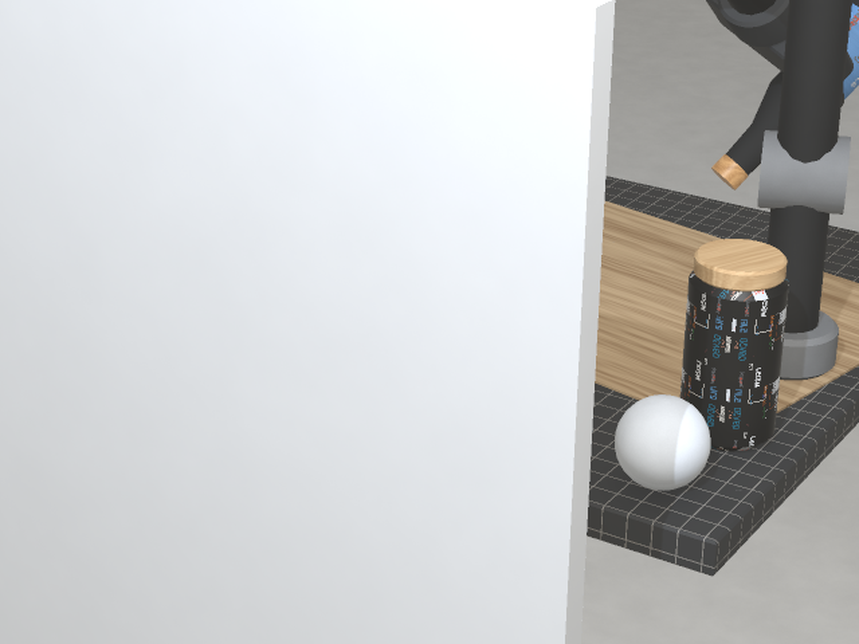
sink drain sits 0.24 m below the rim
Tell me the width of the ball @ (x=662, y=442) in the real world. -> 0.07 m.
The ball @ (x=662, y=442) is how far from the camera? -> 1.34 m.
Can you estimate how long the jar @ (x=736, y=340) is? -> 0.15 m.
